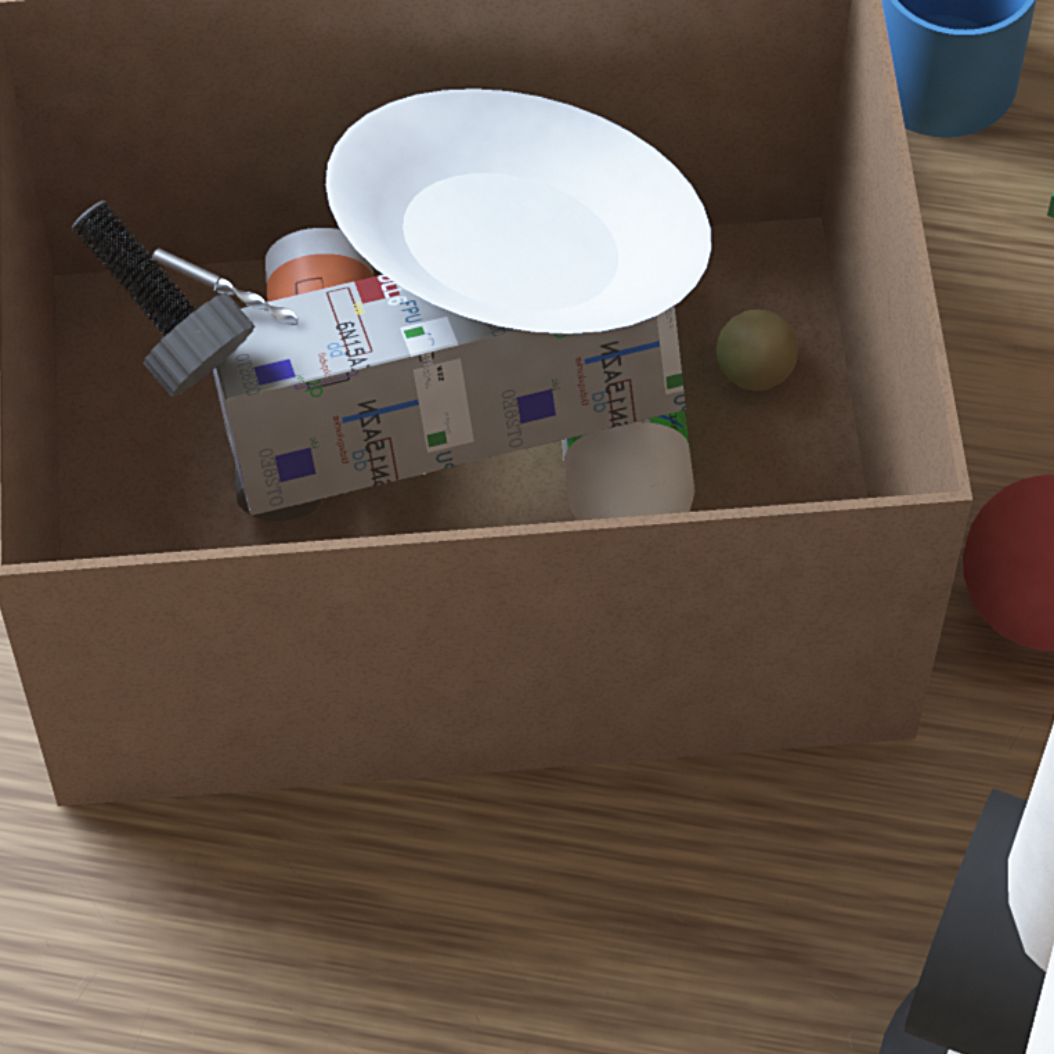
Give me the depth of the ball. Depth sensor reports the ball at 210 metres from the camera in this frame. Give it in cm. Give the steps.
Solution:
210 metres can't be right, so I'll go by the picture.
Real span ≈ 3.9 cm
Edge pixels: (717, 350), (797, 350)
Span in the image = 797 − 717 = 80 px
Focal length ≈ 3270 px
Depth = focal length × real span / span in the image = 3270 × 3.9 / 80 = 159.4 cm
